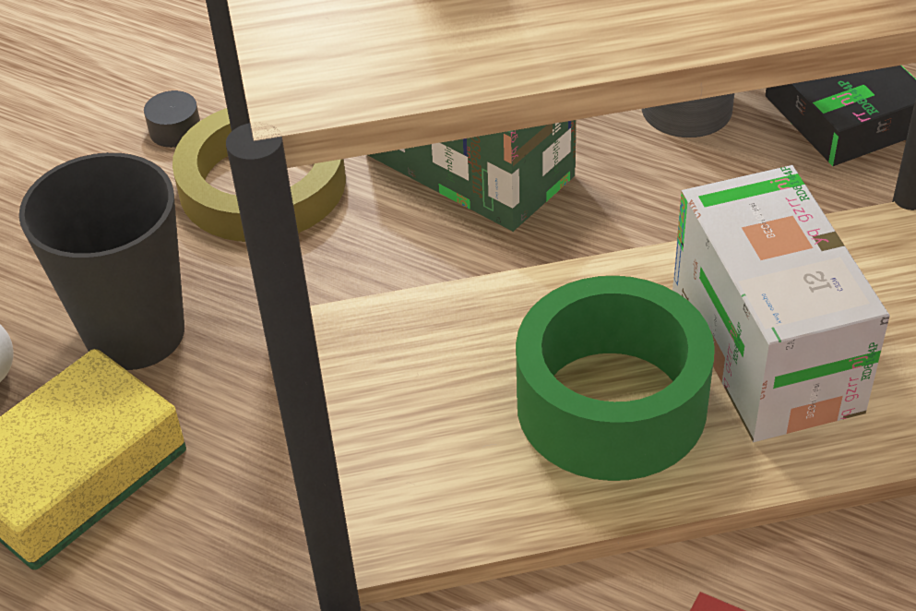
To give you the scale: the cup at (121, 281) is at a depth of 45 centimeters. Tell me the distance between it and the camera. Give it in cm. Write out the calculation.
Depth ≈ 45.0 cm (given)
So the depth is 45.0 cm.
